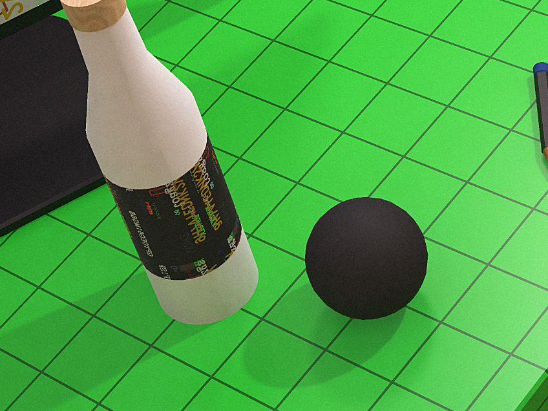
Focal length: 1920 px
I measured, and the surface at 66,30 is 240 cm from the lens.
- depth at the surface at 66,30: 240 cm
